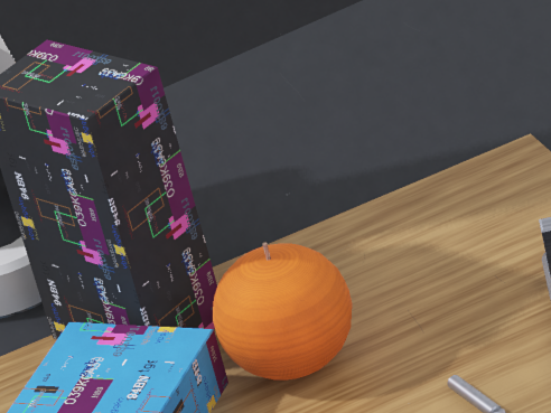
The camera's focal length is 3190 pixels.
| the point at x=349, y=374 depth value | 5.7 ft |
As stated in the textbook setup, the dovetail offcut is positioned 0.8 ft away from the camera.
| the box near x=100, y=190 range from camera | 5.6 ft |
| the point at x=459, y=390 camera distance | 5.5 ft |
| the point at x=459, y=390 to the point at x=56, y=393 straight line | 0.7 ft |
